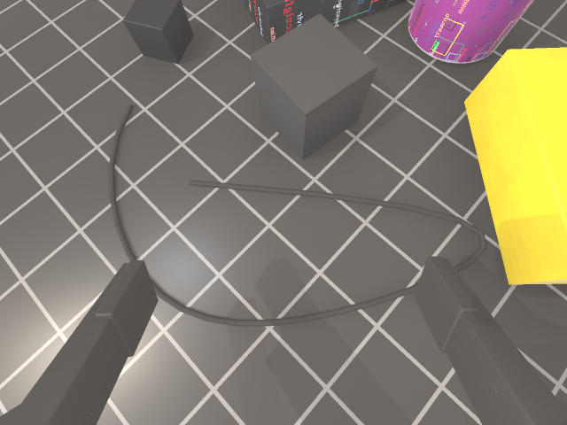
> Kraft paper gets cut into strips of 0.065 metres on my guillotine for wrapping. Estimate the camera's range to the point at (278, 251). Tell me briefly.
0.17 metres, roughly.
